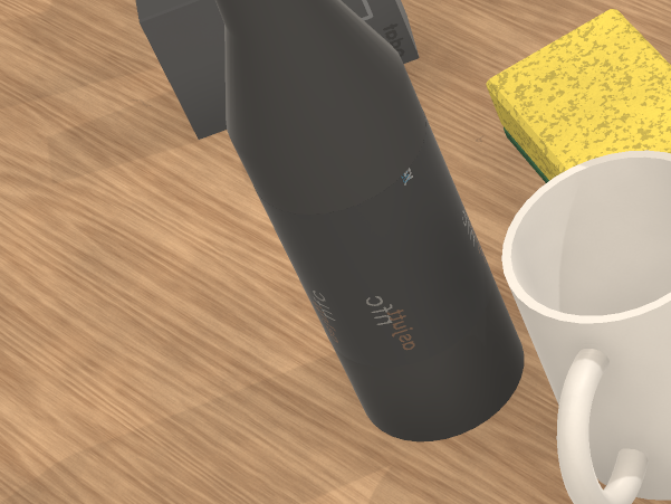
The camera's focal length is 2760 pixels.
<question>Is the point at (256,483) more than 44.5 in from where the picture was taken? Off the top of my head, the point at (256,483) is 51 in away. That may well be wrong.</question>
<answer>Nope</answer>
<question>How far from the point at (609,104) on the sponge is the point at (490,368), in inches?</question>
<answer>4.6</answer>
